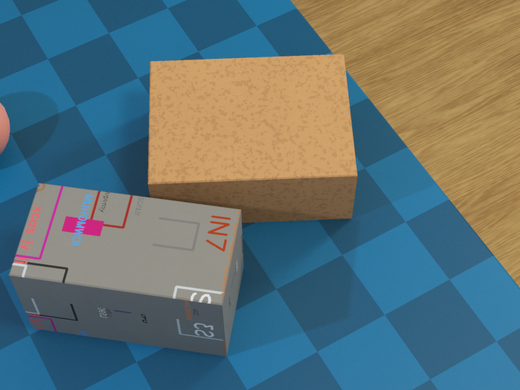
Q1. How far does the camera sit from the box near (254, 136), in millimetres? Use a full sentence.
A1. The camera sees the box near (254, 136) at a depth of 668 millimetres.

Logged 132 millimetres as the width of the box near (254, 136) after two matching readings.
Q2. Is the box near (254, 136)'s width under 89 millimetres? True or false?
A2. False

